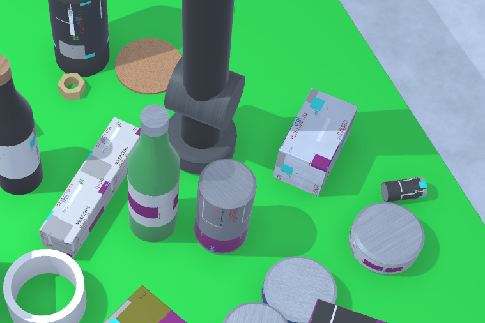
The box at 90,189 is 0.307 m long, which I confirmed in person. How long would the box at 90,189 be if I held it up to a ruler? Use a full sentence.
The overall length of the box at 90,189 works out to 0.307 m.
